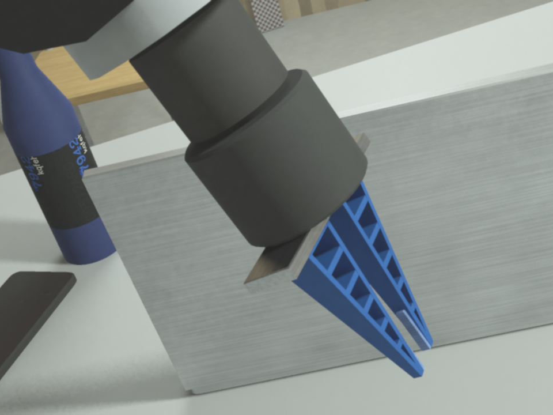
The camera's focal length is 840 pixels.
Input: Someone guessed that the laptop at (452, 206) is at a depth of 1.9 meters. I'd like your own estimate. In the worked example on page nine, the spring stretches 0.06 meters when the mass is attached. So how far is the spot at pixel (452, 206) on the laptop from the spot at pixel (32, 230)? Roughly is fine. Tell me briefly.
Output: The distance is about 0.49 meters.
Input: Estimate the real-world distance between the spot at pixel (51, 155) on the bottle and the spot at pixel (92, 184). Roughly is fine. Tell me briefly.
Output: It comes to 0.25 meters.
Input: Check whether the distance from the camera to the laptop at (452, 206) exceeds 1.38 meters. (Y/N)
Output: N
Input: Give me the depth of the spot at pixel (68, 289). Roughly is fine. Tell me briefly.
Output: I'd say 0.73 meters.
